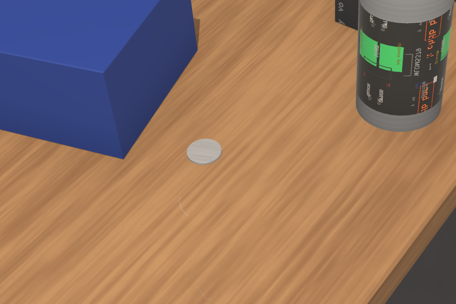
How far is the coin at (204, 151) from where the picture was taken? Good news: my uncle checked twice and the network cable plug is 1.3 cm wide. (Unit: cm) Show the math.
True size ≈ 2.4 cm
Opposite edges: (186, 151), (221, 151)
Size in the image = 221 - 186 = 35 px
Focal length ≈ 840 px
Depth = focal length · true size / size in the image = 840 · 2.4 / 35 = 57.6 cm
